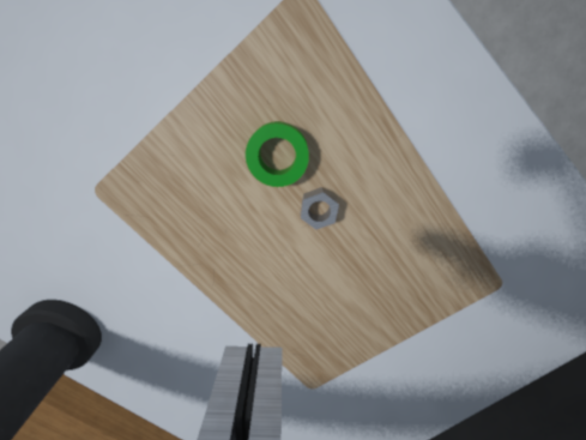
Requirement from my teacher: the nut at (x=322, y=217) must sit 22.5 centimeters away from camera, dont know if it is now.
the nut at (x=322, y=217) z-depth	29.7 centimeters
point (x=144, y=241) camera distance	32.3 centimeters
